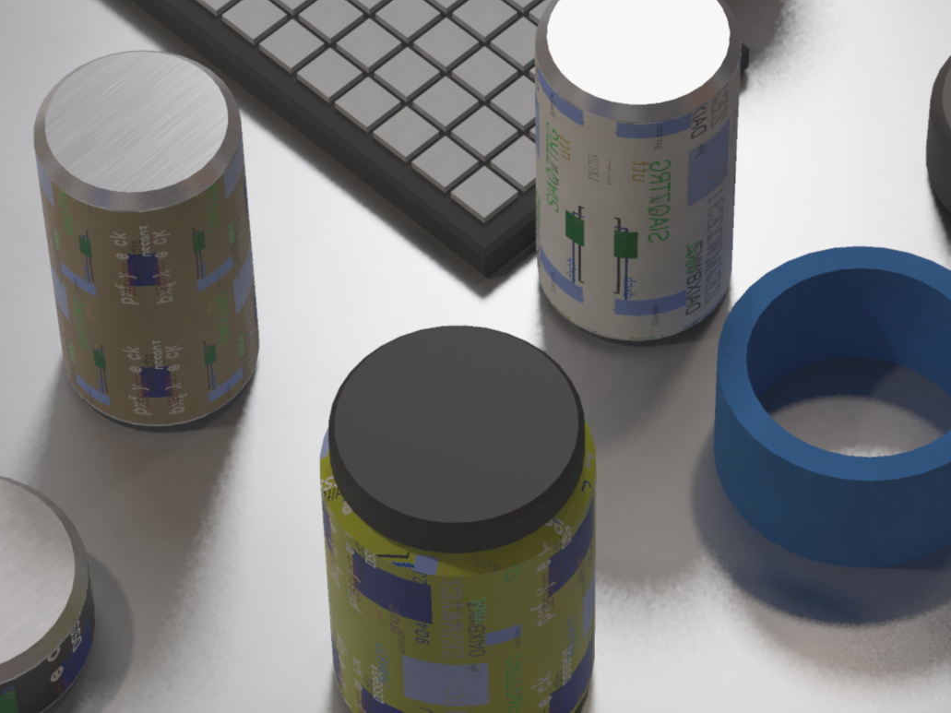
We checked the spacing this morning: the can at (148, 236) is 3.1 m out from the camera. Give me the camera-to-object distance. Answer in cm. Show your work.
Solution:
Depth ≈ 310.0 cm (from the question)
No estimate is needed, so the answer is 310.0 cm.
